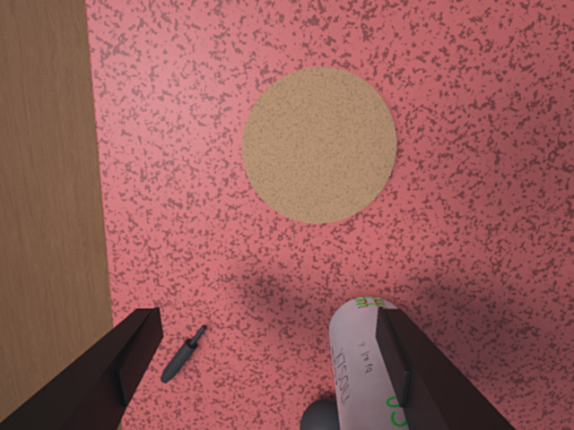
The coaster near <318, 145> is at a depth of 207 millimeters.
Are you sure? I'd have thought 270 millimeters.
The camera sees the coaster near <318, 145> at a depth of 207 millimeters.
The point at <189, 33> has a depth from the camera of 197 millimeters.
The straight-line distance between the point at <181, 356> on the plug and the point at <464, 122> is 243 millimeters.
